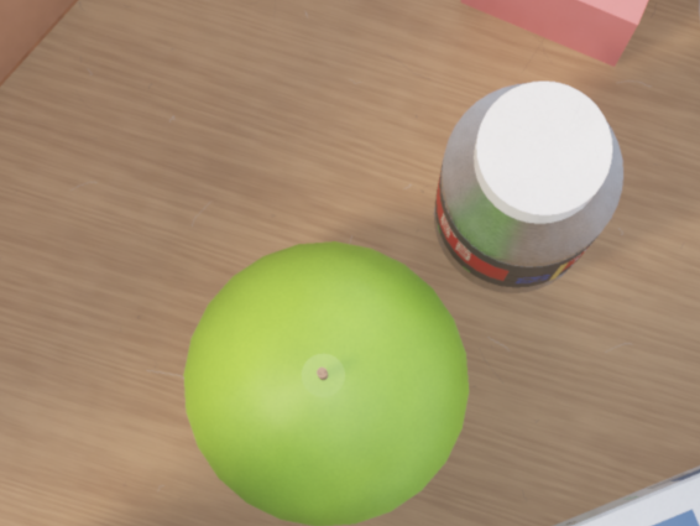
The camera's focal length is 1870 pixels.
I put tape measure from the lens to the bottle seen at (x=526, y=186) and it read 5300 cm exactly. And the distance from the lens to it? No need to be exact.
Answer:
It looks closer to 41 cm, so I'd double-check that 5300 cm.
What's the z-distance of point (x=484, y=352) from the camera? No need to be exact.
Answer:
Approximately 51 cm
